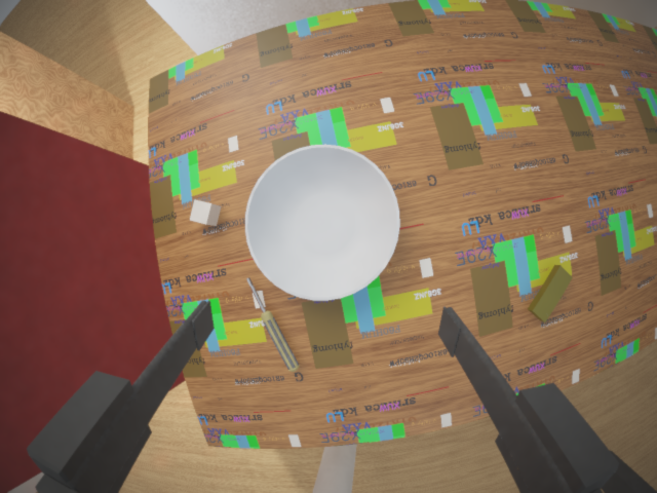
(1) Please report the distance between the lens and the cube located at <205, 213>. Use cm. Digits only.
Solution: 34.3
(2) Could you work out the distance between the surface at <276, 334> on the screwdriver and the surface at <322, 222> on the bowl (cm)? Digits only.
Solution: 14.1
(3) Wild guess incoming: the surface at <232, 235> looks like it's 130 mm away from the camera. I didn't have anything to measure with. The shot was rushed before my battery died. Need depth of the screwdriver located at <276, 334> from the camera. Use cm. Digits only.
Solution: 34.1
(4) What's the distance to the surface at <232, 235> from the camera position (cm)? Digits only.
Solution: 36.5
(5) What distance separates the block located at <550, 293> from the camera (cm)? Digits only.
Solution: 29.7
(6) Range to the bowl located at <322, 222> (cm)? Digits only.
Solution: 34.6
